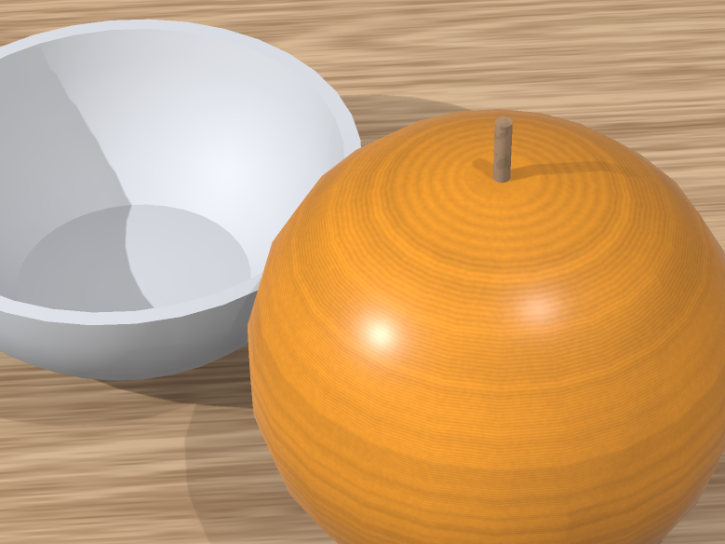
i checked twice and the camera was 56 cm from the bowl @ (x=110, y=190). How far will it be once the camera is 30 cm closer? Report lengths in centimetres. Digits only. 26
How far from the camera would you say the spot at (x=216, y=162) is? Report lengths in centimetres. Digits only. 55.8
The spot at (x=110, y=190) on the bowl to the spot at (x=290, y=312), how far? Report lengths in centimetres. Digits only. 13.3
